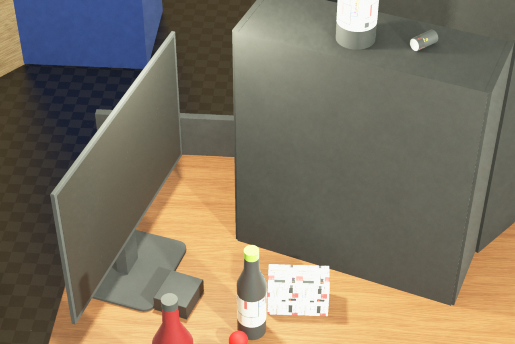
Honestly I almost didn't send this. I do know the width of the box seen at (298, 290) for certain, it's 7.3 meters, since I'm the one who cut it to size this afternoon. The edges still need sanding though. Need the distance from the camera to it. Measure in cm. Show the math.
7.3 meters can't be right, so I'll go by the picture.
Real size: about 12.6 cm
Edges: (268, 289), (329, 291)
Size in the image = sqrt((329 - 268)^2 + (291 - 289)^2) = 61 px
Focal length: about 1070 px
Depth = focal length * real size / size in the image = 1070 * 12.6 / 61 = 221.0 cm
